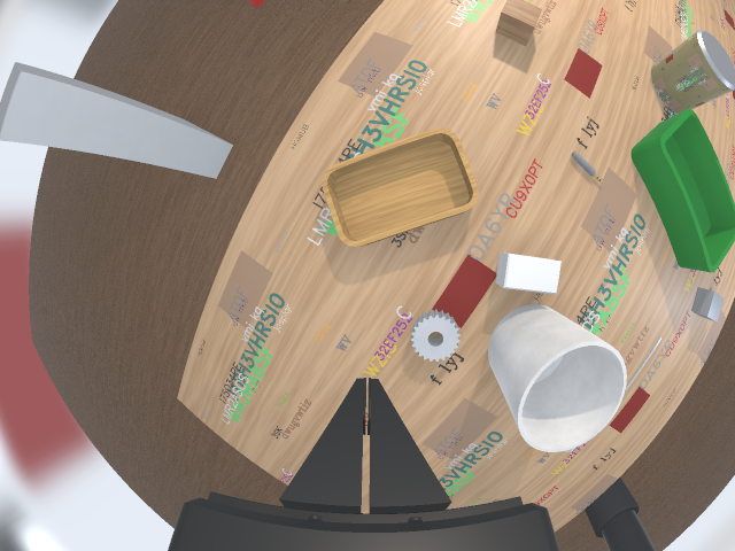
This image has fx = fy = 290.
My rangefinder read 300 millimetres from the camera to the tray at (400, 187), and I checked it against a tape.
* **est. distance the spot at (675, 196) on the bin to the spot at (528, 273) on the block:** 225 millimetres
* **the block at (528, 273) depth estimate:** 253 millimetres
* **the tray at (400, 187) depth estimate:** 300 millimetres
